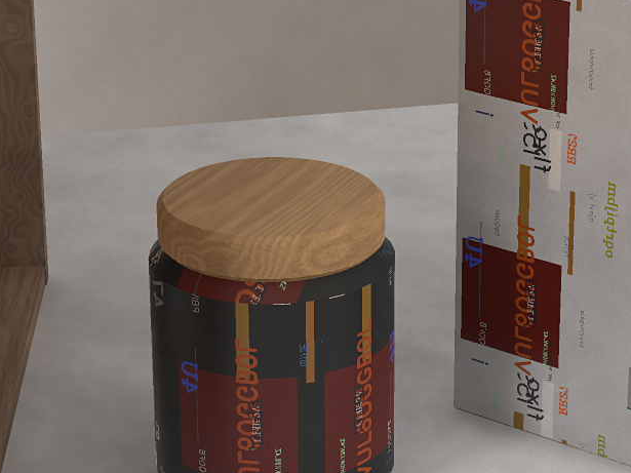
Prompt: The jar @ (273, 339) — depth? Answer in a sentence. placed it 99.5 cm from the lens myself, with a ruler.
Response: That's 99.5 cm.

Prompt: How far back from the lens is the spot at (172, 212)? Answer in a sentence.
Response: The camera is 100.9 cm from the spot at (172, 212).

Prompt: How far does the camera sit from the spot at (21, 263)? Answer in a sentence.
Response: The depth is 125.3 cm.

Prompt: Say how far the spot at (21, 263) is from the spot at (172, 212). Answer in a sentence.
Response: It comes to 26 cm.

